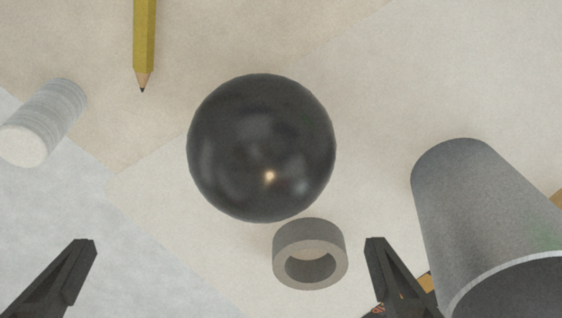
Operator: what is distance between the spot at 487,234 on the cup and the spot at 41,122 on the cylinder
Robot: Going straight from the spot at 487,234 on the cup to the spot at 41,122 on the cylinder covers 18.6 cm.
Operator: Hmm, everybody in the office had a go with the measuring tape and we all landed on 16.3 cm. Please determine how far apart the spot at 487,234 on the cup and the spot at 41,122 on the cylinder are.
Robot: The spot at 487,234 on the cup and the spot at 41,122 on the cylinder are 16.3 cm apart.
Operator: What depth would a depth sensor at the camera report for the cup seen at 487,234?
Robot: The cup seen at 487,234 is at a depth of 14.2 cm.
